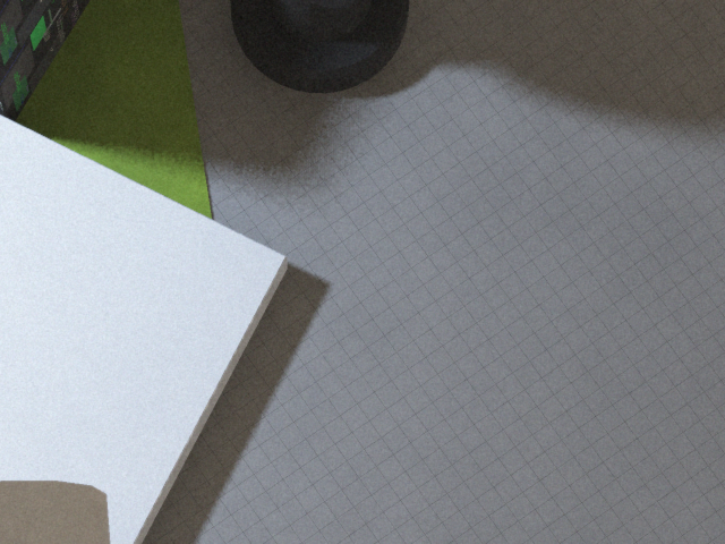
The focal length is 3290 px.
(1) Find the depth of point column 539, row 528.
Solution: About 1.9 m
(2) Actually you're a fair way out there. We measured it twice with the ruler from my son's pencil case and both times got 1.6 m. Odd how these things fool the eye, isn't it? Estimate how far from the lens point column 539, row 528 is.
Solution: 1.6 m
